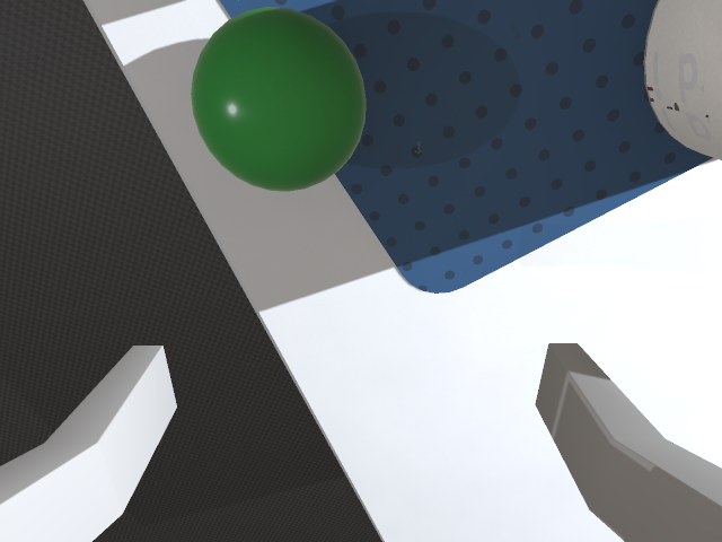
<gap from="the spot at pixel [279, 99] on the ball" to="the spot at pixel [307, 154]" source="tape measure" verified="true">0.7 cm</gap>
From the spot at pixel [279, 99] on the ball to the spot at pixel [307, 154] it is 0.7 cm.
